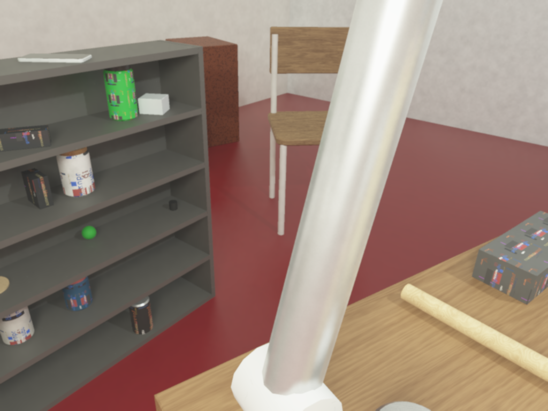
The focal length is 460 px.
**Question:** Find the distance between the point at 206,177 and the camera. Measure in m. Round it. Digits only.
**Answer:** 1.47

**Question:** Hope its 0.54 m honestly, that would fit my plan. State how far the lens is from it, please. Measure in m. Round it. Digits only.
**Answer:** 1.47

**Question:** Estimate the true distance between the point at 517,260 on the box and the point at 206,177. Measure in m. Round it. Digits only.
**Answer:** 0.99

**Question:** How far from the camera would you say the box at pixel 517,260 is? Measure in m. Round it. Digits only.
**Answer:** 0.68

